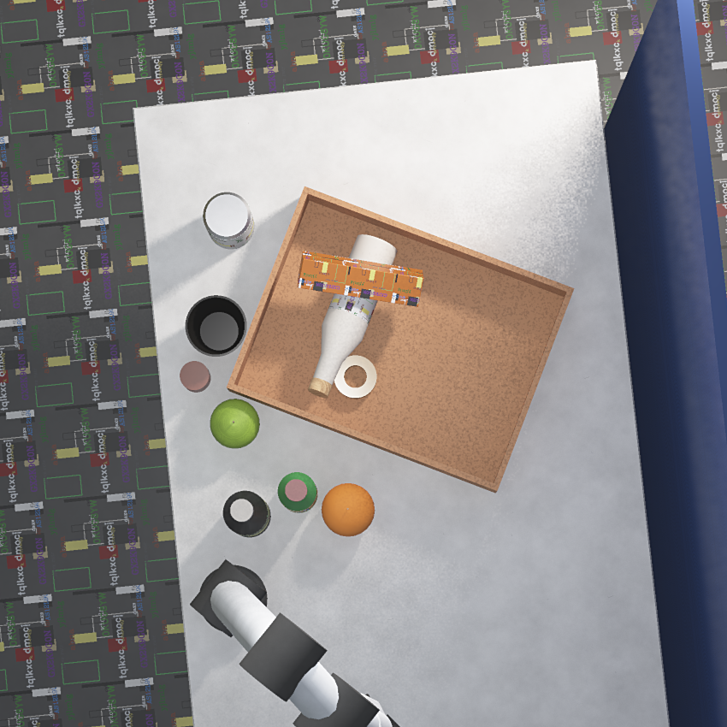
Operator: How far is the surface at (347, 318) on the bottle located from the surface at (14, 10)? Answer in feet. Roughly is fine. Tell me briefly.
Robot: About 4 ft.
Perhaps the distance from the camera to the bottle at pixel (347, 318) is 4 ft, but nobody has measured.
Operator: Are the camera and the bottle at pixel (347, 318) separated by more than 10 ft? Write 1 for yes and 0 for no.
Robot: 1
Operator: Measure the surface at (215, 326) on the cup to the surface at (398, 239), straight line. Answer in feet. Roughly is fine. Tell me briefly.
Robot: Just about 1 ft.
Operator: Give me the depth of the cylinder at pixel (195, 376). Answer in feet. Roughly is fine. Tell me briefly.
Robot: I'd estimate 15 ft.
